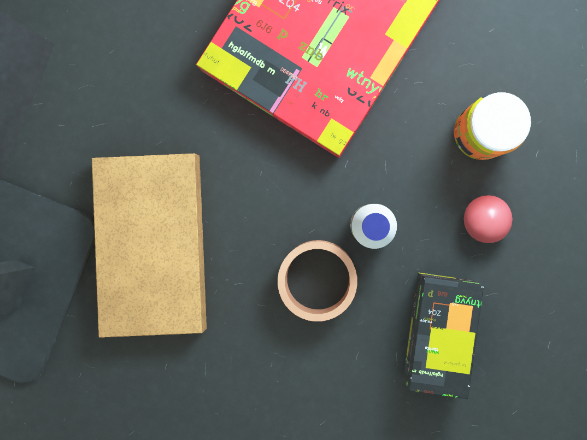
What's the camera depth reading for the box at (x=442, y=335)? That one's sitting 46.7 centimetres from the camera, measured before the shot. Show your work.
Distance from the camera = 46.7 cm (from the question)
No estimate is needed, so the answer is 46.7 cm.
